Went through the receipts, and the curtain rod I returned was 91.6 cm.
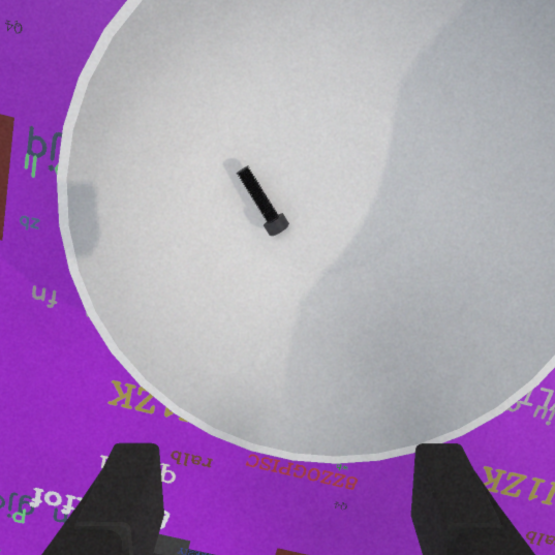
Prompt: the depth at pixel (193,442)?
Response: Looks like 27.7 cm.

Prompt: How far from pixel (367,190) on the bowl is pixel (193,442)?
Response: approx 14.2 cm

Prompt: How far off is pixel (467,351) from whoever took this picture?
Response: I'd estimate 22 cm.

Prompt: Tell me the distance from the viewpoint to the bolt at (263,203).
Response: 22.8 cm, roughly.

